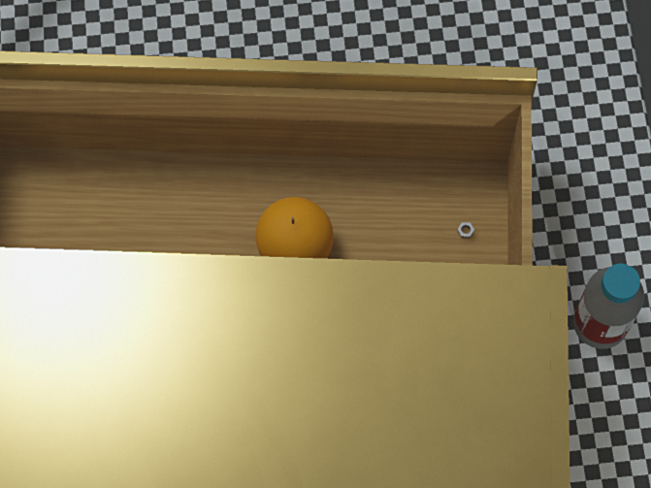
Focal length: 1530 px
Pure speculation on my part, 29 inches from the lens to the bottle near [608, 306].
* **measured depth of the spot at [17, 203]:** 54.2 inches.
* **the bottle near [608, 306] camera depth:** 49.4 inches.
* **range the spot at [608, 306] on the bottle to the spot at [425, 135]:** 8.7 inches.
